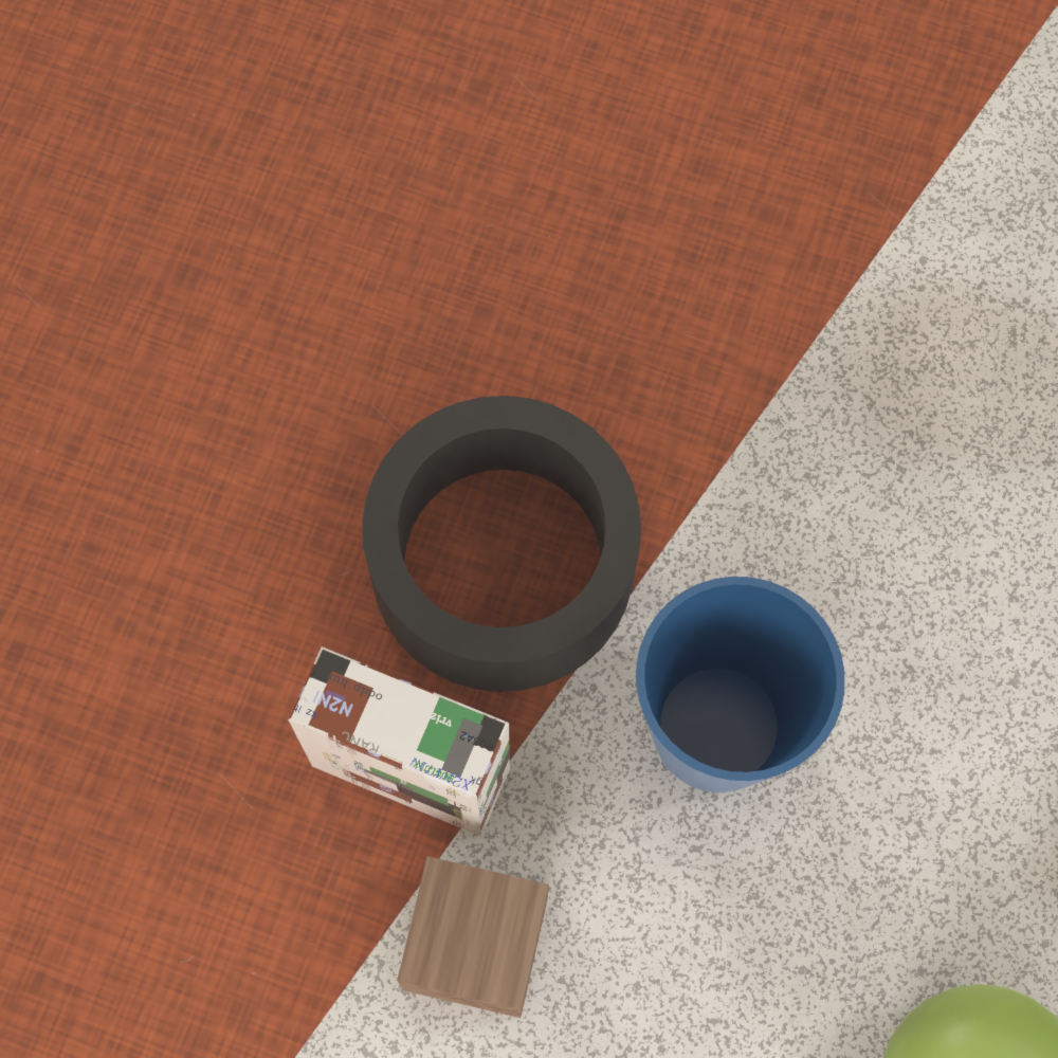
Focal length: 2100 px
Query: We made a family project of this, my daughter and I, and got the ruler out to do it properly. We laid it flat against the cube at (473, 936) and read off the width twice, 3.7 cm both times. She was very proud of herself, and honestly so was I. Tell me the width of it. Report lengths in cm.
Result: 3.7
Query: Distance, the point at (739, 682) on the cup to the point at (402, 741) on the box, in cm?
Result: 12.9
